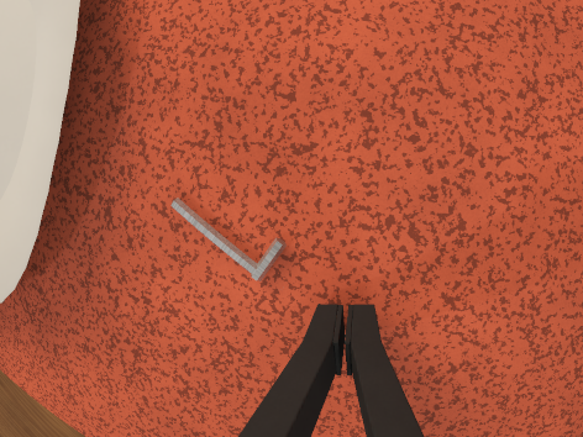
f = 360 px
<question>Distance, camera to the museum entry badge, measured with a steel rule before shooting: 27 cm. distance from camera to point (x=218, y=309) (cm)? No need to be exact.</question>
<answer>14 cm</answer>
